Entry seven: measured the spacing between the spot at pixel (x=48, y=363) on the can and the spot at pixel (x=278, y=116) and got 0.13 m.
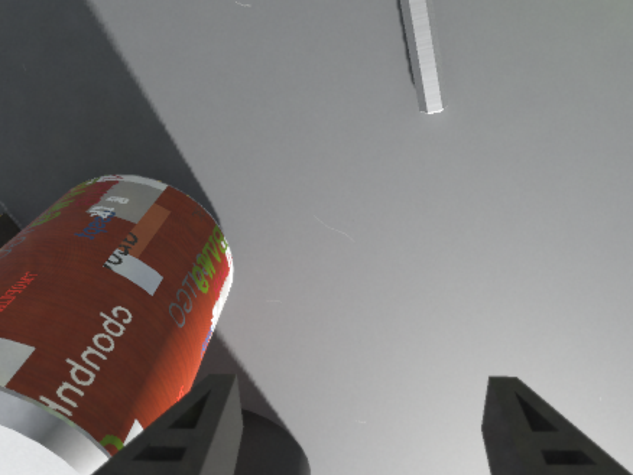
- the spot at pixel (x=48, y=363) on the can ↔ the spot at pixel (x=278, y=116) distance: 0.13 m.
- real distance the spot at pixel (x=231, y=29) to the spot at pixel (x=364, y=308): 0.148 m.
